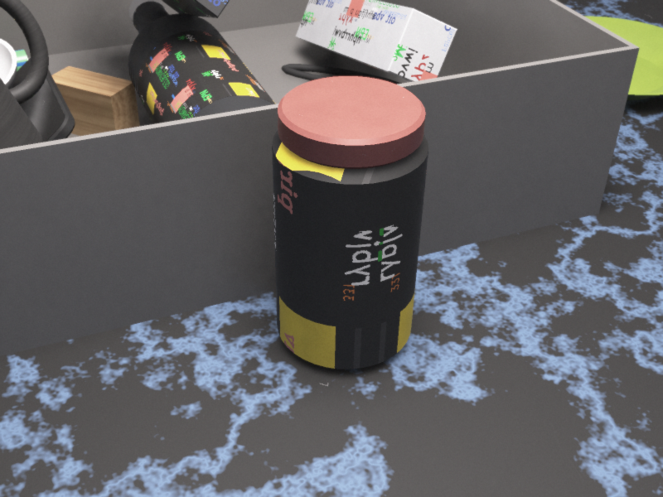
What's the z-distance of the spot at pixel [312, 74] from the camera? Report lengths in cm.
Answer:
It's roughly 72.8 cm from the lens.
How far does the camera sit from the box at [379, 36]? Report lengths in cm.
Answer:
About 62.5 cm from the camera.
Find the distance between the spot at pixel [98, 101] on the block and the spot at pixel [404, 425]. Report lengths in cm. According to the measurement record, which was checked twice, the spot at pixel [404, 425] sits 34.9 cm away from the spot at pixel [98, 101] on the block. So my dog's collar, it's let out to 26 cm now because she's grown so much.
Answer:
I get 34.9 cm.
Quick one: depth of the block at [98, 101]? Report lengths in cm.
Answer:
61.5 cm.
